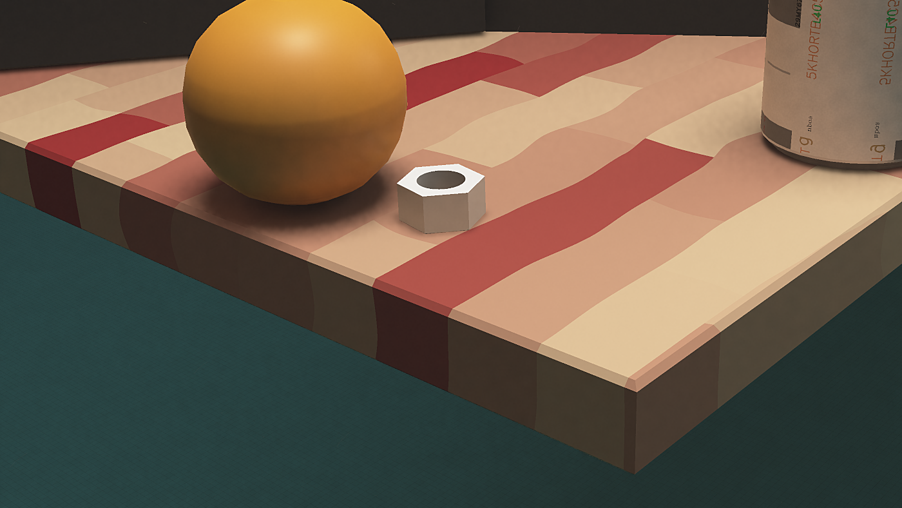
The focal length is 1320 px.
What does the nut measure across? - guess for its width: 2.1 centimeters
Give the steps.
Depth ≈ 44.0 cm
Edges: (398, 202), (484, 195)
Apparent size = √((484 - 398)² + (202 - 195)²) = 86 px
Actual size = depth · apparent size / focal length = 44.0 · 86 / 1320 = 2.9 cm
